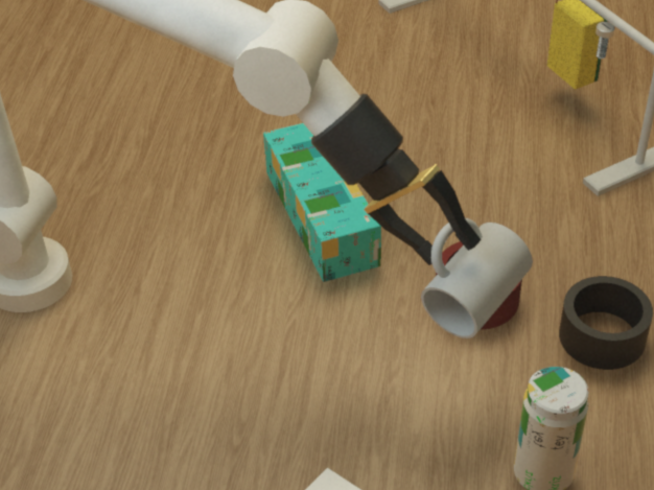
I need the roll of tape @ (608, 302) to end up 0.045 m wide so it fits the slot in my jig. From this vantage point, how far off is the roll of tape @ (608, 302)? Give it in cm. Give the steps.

Actual span ≈ 9.3 cm
Opposite edges: (562, 314), (648, 331)
Span in the image = √((648 - 562)² + (331 - 314)²) = 88 px
Focal length ≈ 1180 px
Distance from the camera = focal length · actual span / span in the image = 1180 · 9.3 / 88 = 124.7 cm
